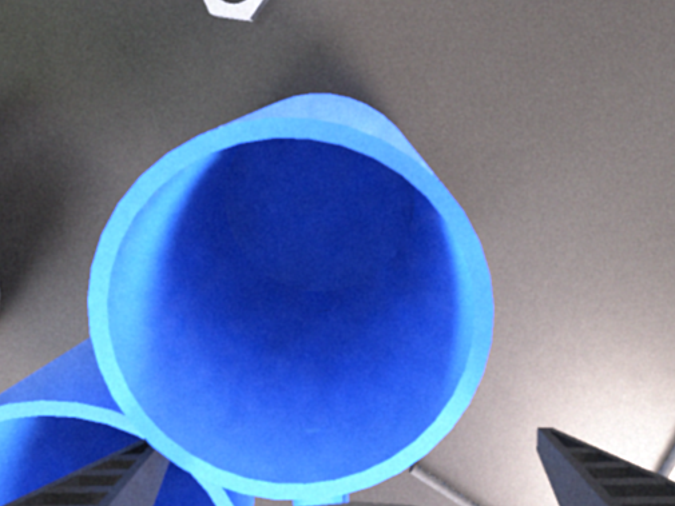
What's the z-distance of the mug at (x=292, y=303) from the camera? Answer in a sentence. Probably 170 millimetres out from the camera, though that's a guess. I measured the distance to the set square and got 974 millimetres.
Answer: The mug at (x=292, y=303) sits about 209 millimetres away.
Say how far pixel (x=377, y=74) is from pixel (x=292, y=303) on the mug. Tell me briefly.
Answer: Looks like 74 millimetres.
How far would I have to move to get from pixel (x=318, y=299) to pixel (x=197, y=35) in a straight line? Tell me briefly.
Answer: approx 88 millimetres
